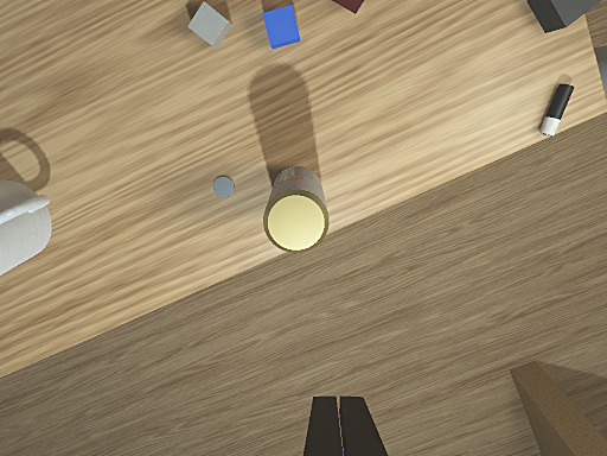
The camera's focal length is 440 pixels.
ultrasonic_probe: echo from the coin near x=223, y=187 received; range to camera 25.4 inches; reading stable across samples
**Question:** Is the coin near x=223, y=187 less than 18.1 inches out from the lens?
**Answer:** No

